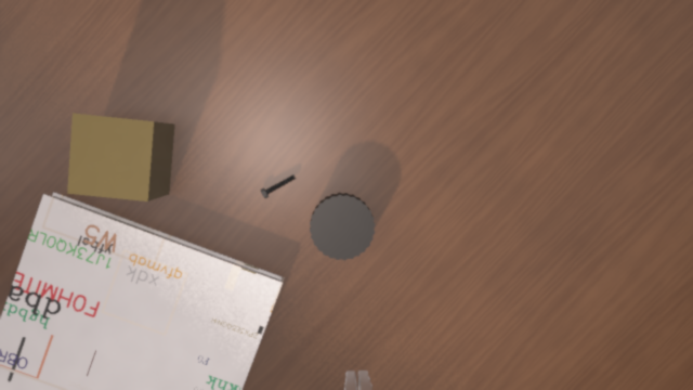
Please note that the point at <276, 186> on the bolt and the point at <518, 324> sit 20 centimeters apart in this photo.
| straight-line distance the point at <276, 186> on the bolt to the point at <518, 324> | 20 centimeters |
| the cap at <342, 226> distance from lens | 40.3 centimeters |
